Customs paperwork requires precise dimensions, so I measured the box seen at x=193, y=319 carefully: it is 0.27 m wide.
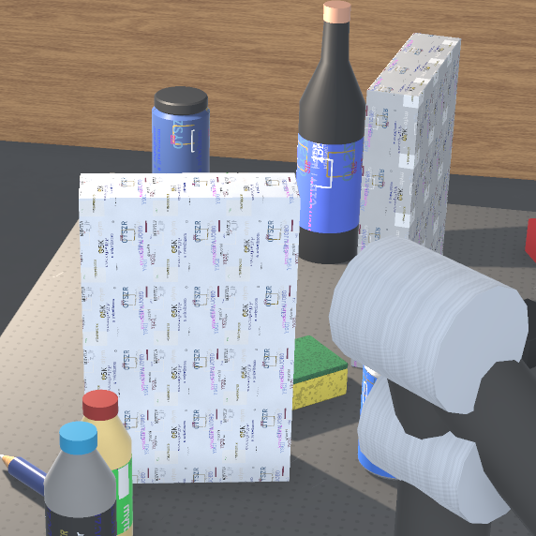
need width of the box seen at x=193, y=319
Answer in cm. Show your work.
Real size ≈ 27.0 cm (from the question)
No estimate is needed, so the answer is 27.0 cm.
